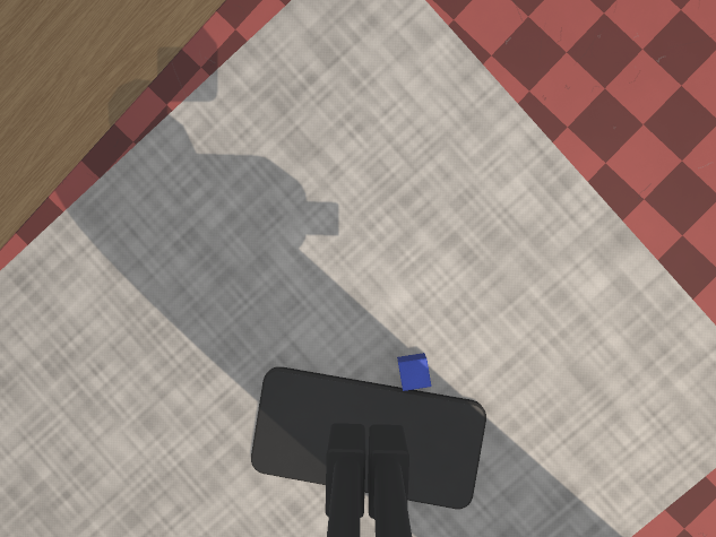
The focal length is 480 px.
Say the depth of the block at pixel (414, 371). About 12.8 inches.
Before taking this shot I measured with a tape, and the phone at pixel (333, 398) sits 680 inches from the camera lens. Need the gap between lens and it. It looks closer to 13.3 inches, so I'd double-check that 680 inches.
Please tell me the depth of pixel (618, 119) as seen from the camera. About 13.2 inches.
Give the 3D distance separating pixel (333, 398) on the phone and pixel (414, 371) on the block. About 2.4 inches.
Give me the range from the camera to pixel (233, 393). About 13.8 inches.
